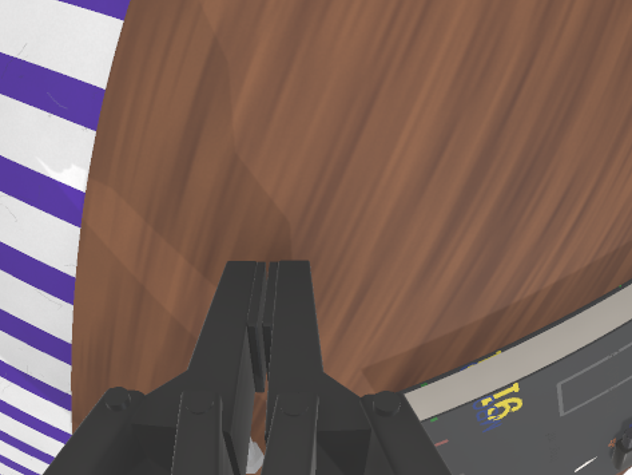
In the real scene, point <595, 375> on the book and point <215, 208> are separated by 140 mm, point to point.
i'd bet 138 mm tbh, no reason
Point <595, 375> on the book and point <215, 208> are 140 mm apart.
